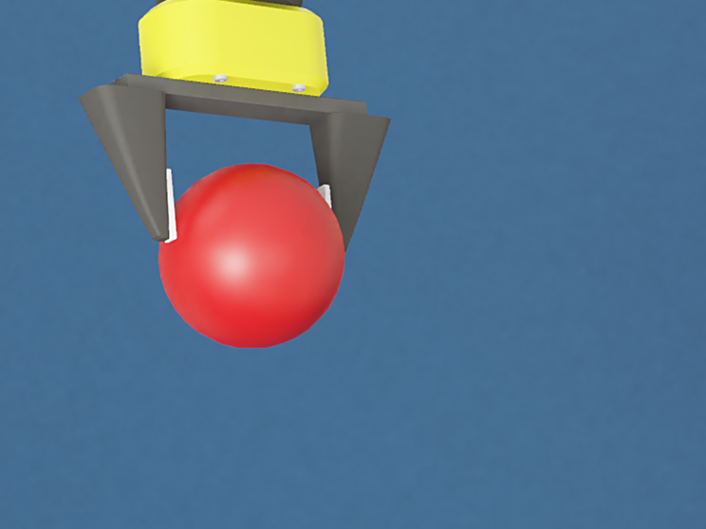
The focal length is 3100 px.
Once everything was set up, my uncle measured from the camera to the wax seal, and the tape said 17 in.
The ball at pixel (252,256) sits 42.5 in from the camera.
